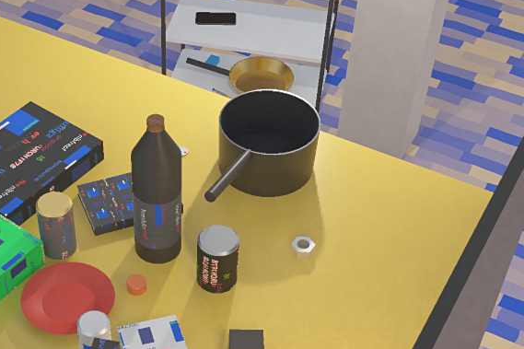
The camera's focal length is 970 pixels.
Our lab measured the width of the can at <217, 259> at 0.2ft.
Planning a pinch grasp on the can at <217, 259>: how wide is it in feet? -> 0.2ft
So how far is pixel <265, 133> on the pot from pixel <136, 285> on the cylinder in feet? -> 1.4ft
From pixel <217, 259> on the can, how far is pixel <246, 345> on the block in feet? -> 0.4ft
